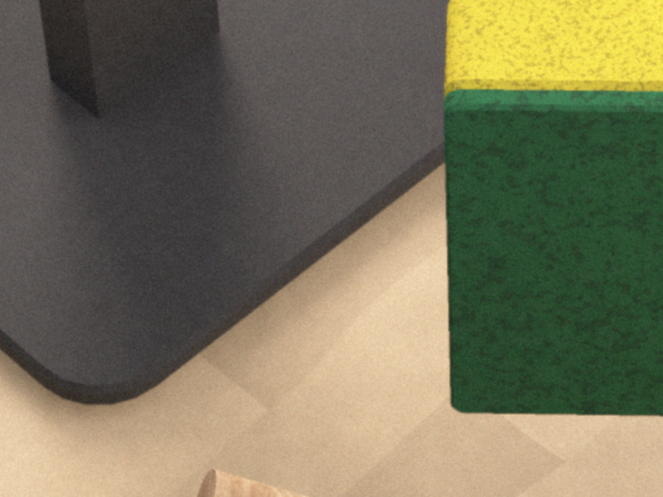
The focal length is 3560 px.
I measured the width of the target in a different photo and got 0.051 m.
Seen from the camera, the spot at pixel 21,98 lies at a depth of 1.199 m.
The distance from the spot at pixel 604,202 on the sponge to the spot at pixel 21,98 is 0.438 m.
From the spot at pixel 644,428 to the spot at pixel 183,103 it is 0.197 m.
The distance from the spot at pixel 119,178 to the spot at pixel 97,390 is 0.085 m.
